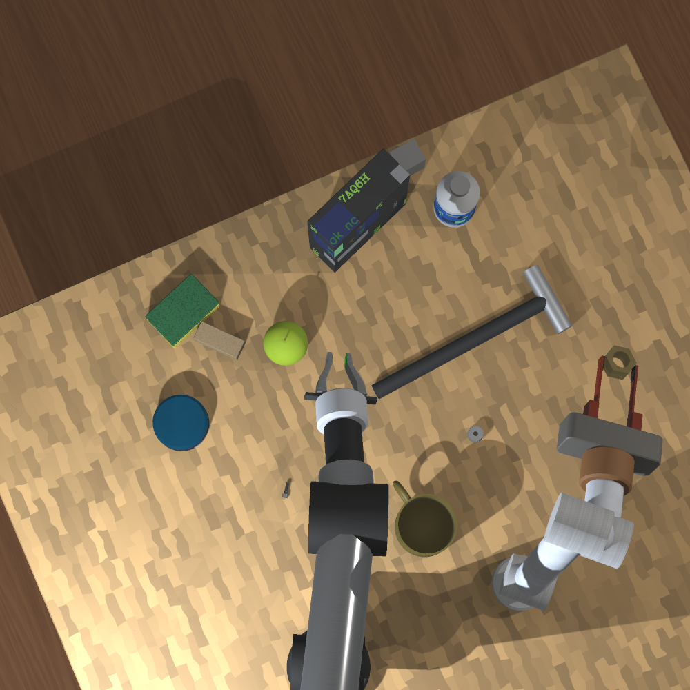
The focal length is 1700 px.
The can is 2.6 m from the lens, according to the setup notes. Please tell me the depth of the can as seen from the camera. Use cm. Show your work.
Distance from the camera: about 260.0 cm (your figure)
So the depth is 260.0 cm.
